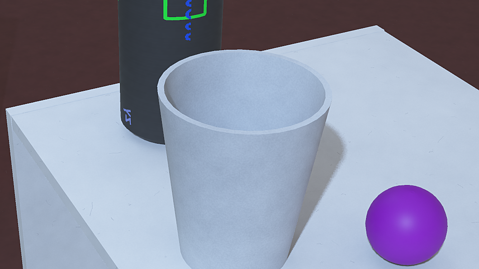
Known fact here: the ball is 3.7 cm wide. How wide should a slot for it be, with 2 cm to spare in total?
5.7 cm.

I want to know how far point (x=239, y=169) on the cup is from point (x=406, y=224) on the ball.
9 cm.

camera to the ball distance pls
40.6 cm.

